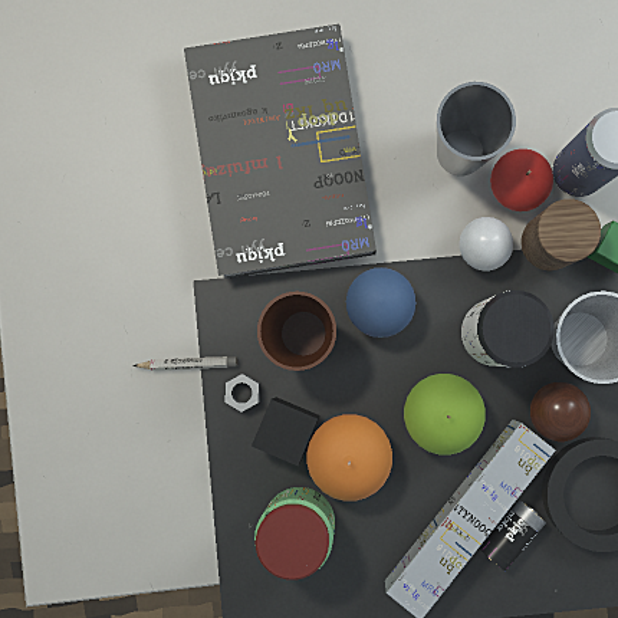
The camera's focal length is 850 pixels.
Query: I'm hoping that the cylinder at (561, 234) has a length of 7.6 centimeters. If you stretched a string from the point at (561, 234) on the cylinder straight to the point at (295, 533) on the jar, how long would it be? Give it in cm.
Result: 35.6 centimeters
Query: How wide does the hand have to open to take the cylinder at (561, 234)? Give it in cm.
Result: 5.3 centimeters
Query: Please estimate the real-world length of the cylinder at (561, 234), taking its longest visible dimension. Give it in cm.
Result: 7.8 centimeters
